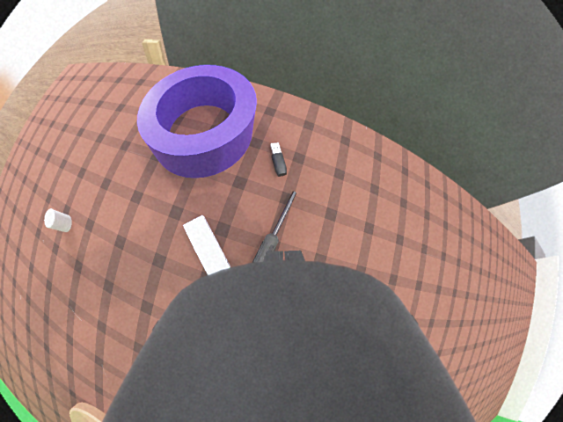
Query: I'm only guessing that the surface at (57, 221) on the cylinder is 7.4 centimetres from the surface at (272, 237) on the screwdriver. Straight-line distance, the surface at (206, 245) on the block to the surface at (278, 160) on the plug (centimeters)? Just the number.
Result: 10.7
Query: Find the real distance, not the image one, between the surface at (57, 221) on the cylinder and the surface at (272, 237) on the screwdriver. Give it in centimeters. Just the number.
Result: 23.2
